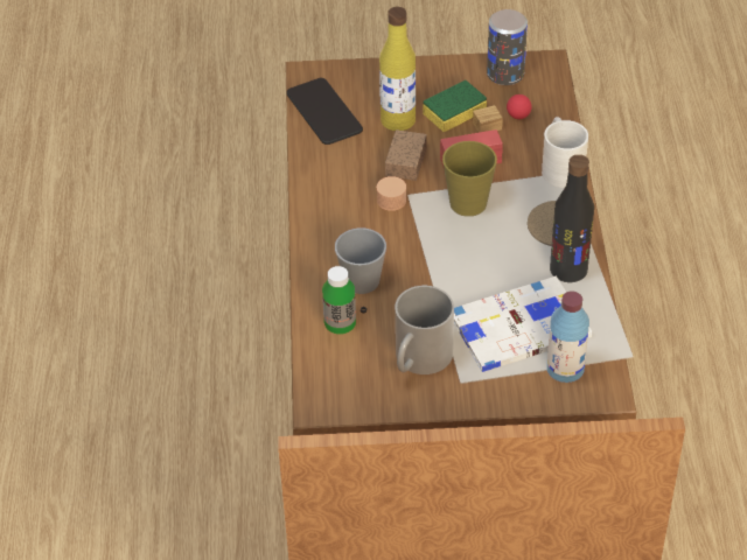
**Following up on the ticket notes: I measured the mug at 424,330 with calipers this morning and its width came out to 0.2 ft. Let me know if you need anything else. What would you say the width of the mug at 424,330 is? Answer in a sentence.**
The mug at 424,330 has a width of 0.2 ft.

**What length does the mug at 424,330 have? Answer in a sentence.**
The true length of the mug at 424,330, not its pixel size, is 0.3 ft.

